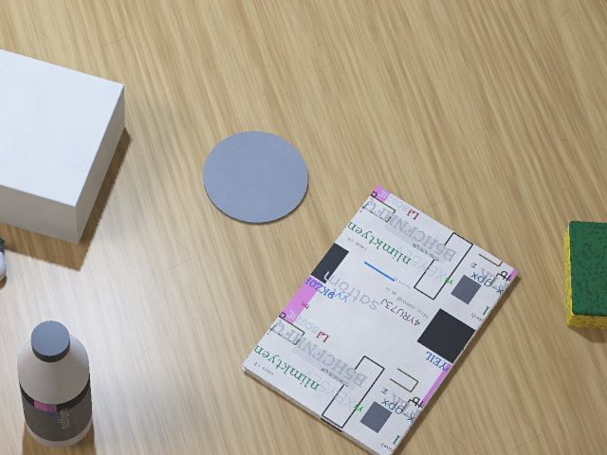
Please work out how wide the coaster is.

0.1 m

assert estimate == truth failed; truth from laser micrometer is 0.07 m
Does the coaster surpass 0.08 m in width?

no

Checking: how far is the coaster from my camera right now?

1.27 m

